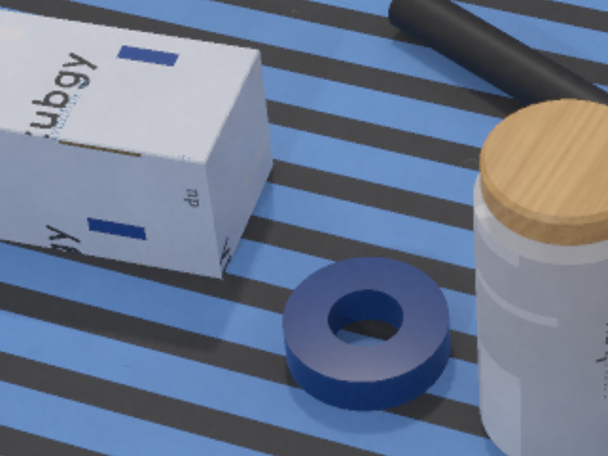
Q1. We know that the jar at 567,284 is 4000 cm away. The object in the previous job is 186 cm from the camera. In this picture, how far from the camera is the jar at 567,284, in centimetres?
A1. I think there's been a mix-up: it looks like 83 cm, not 4000 cm.

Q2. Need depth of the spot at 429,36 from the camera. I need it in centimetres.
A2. 109 cm.

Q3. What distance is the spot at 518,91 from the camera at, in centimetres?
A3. 106 cm.

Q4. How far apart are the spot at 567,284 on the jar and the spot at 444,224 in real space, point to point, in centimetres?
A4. 19 cm.

